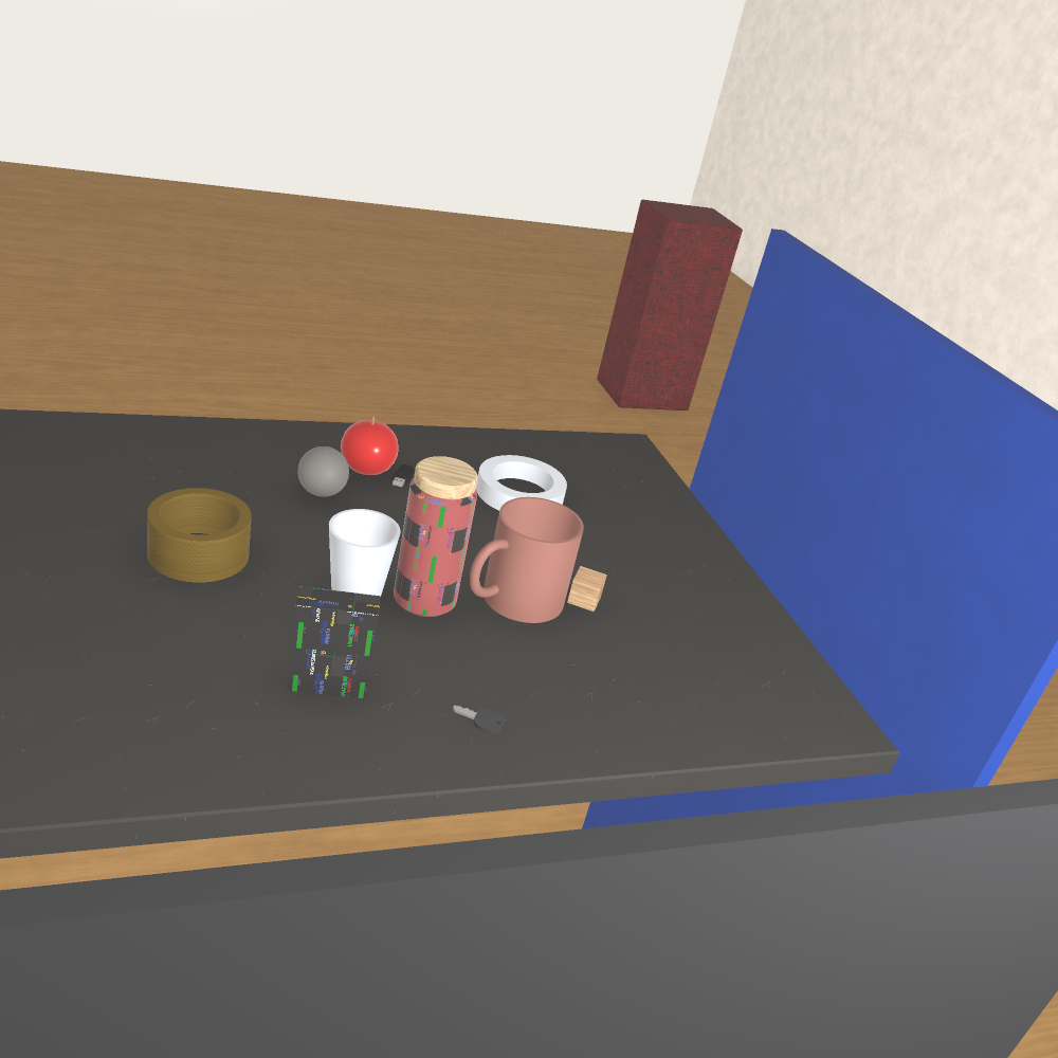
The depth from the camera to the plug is 123.3 cm.
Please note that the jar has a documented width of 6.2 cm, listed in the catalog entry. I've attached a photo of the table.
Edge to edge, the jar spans 6.2 cm.
